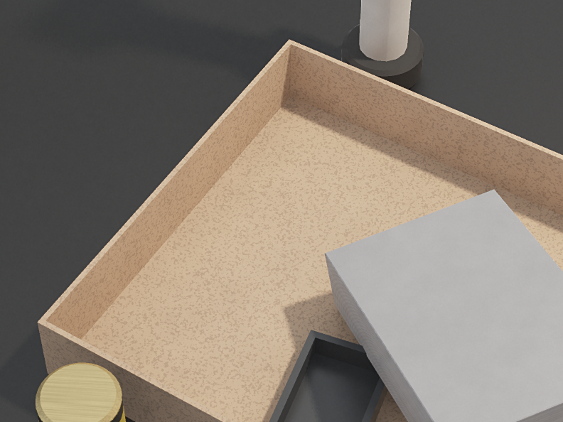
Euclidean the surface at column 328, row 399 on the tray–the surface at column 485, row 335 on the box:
16.2 cm.
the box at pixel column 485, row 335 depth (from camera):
122.4 cm.
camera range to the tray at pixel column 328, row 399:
131.1 cm.
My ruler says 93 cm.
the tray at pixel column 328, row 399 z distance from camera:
93 cm.
